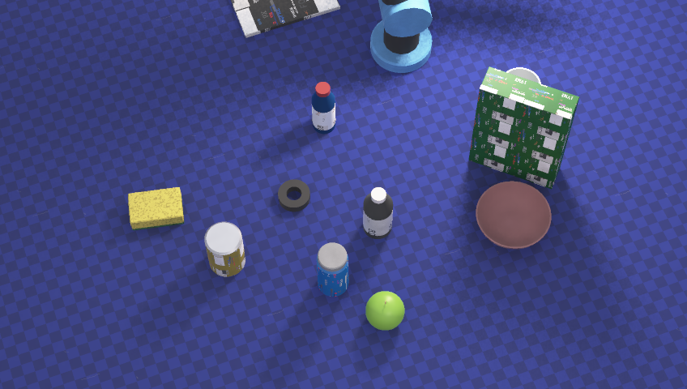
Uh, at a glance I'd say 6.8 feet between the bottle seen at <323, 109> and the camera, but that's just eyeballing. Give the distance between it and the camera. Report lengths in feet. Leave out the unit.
9.2
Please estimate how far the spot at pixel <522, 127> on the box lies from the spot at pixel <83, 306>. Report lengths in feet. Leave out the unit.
3.1
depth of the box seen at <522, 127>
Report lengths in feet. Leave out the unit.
8.8
